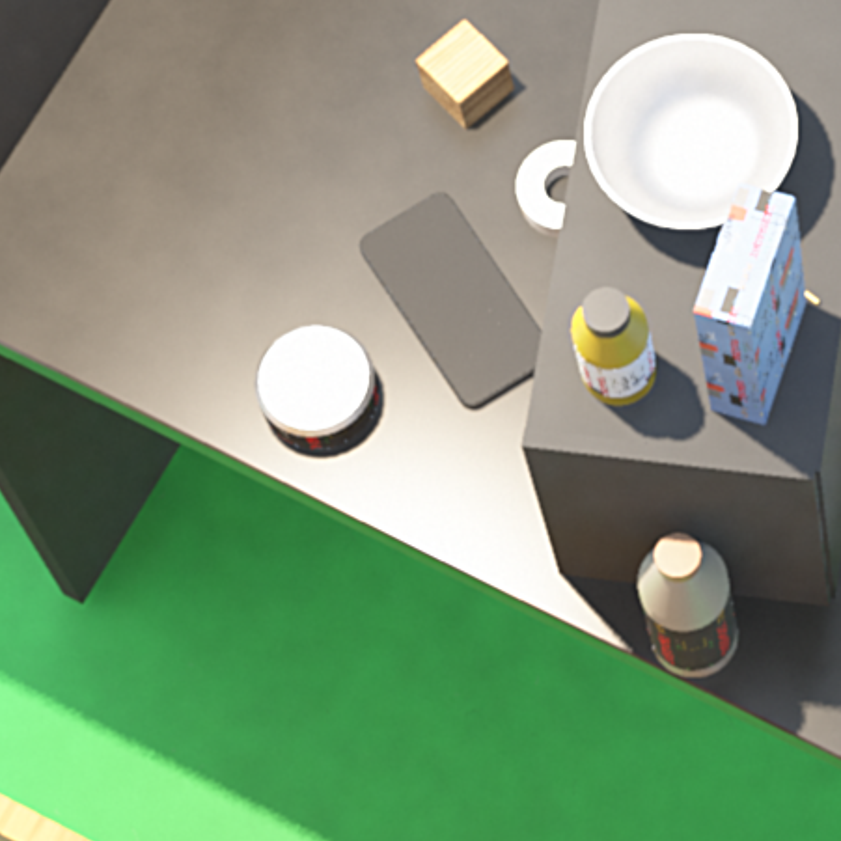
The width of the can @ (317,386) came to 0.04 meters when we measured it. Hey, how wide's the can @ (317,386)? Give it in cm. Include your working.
Physical size = 4.0 cm, as given
There's nothing to calculate: the width is 4.0 cm.
